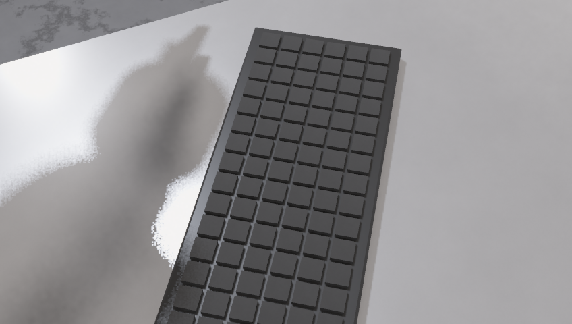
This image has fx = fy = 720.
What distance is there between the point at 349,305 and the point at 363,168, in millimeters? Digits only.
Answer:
111
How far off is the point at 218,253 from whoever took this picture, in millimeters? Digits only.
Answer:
495
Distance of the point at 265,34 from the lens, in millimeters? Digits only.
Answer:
622
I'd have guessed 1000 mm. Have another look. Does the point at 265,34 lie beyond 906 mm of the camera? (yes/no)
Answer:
No.
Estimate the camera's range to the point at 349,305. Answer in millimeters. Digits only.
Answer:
476
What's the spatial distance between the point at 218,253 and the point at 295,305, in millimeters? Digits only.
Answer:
65
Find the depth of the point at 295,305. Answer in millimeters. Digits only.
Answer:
476
